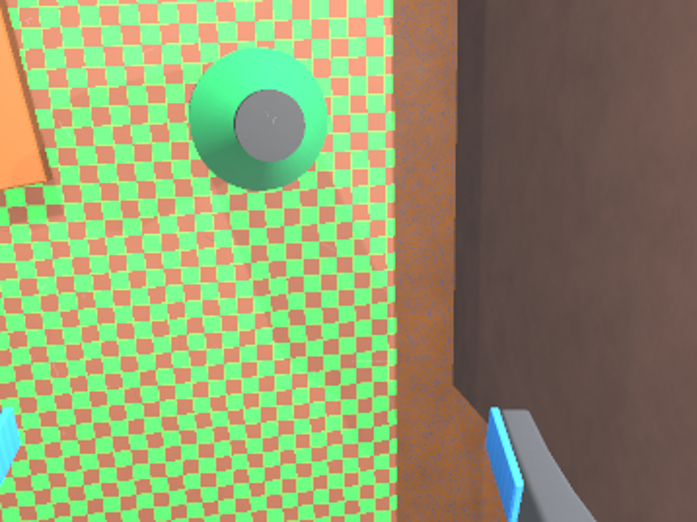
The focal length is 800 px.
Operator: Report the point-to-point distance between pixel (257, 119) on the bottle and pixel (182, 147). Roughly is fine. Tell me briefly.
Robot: Somewhere around 8 in.
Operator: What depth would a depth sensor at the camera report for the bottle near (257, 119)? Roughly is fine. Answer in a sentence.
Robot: The bottle near (257, 119) sits about 14 in away.
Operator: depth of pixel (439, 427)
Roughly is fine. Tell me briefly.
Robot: Around 52 in.
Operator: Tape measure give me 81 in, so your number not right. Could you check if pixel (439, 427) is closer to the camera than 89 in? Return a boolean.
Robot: true
